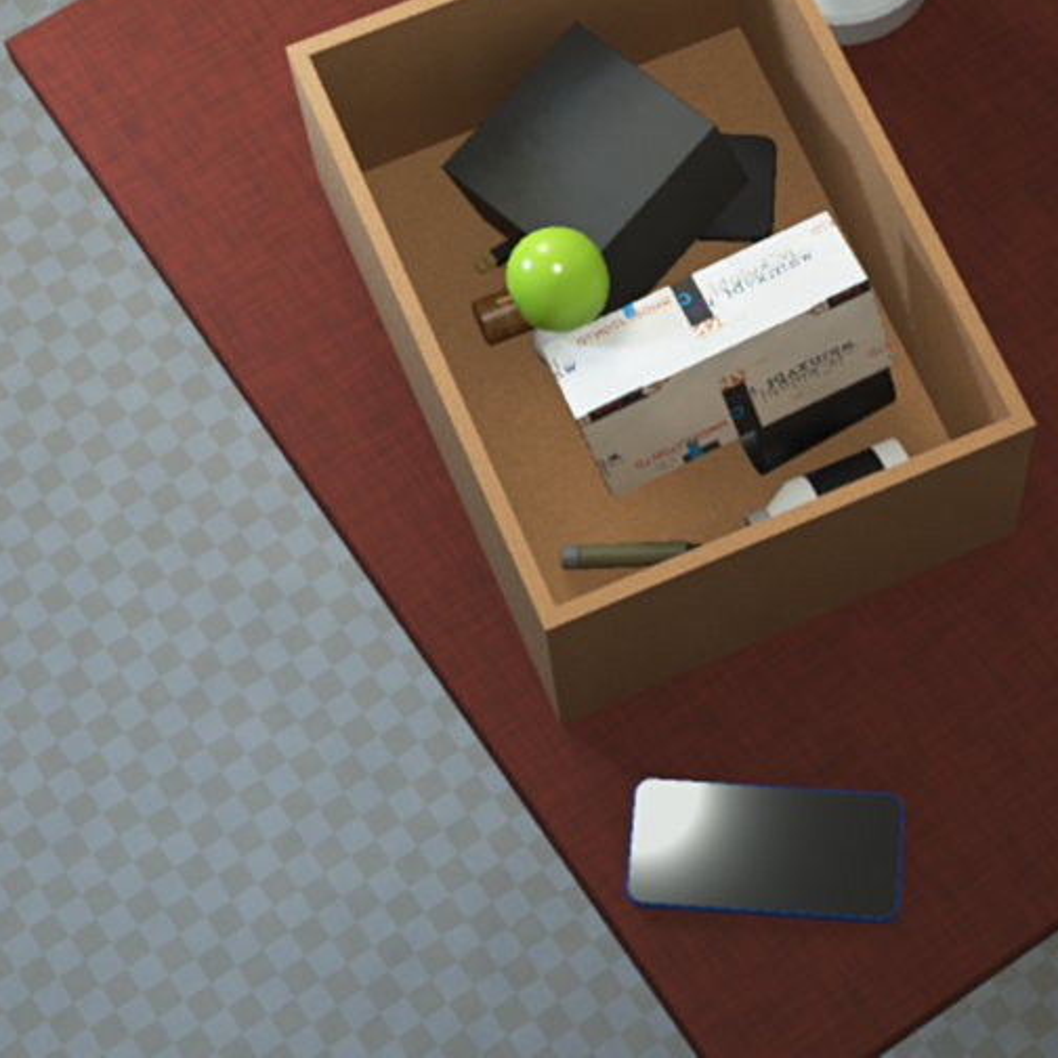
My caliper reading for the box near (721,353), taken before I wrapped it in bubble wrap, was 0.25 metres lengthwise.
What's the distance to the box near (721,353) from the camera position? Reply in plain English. 2.61 metres.
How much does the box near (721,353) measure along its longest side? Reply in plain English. The answer is 0.25 metres.
